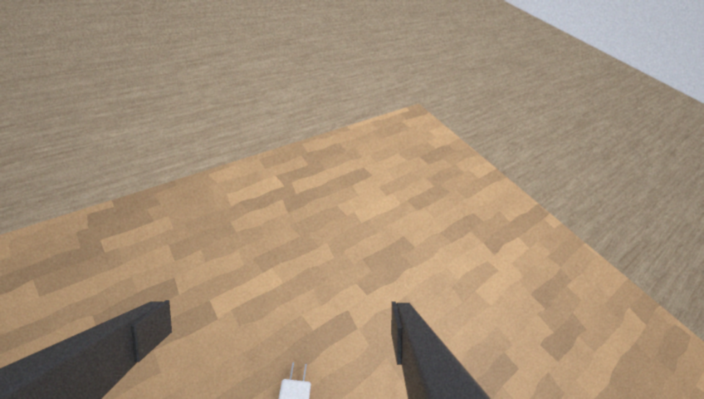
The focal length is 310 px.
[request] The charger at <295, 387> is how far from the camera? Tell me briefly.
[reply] Roughly 11.5 in from the viewpoint.
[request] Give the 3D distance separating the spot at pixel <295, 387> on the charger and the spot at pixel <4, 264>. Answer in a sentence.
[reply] That's roughly 13.5 in.
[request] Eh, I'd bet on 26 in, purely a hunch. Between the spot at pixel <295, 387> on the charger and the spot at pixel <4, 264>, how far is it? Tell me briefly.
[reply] Around 13.5 in.
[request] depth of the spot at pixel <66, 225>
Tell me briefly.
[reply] Around 14.8 in.
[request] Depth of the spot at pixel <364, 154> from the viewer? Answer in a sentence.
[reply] It's 21.3 in away.
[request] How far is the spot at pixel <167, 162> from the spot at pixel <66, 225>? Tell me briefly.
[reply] approx 52.3 in
